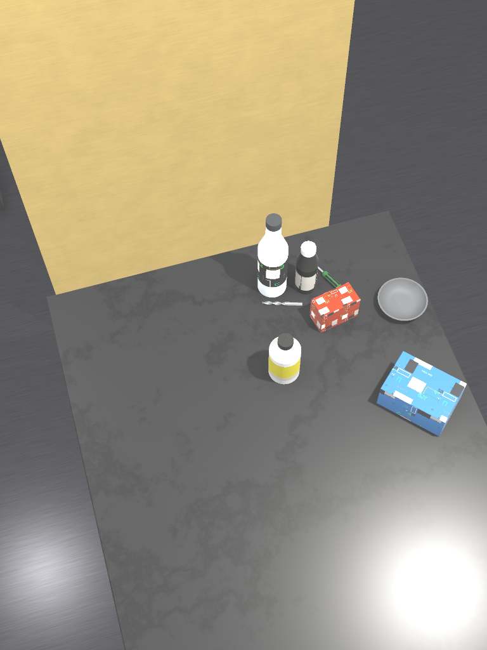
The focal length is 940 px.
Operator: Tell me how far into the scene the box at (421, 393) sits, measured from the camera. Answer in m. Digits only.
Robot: 1.76
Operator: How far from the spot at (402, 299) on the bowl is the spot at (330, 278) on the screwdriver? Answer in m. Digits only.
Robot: 0.16
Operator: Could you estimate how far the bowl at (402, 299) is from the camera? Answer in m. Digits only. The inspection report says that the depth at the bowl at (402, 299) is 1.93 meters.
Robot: 1.93
